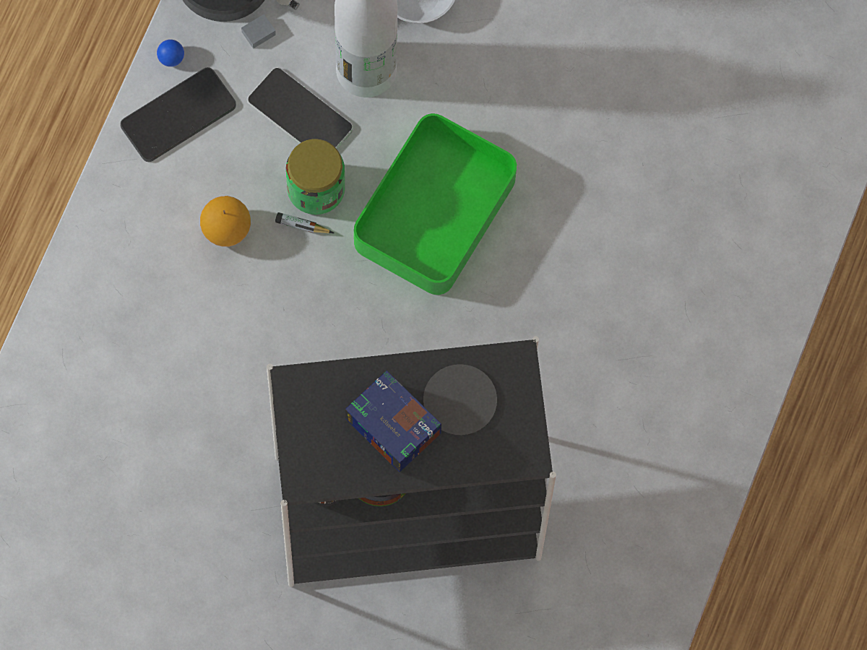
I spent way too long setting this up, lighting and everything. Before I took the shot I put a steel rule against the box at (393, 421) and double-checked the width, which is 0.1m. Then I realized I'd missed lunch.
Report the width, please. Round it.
0.1m
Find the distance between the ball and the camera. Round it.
About 5m
